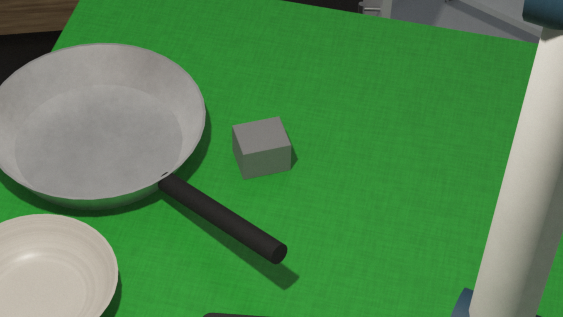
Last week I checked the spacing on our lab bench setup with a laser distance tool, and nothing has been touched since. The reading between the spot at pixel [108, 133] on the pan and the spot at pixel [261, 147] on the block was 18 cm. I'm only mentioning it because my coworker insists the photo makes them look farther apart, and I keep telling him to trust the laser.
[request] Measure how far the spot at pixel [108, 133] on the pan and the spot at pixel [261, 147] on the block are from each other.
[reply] 18 cm
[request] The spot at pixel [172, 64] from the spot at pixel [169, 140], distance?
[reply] 9 cm
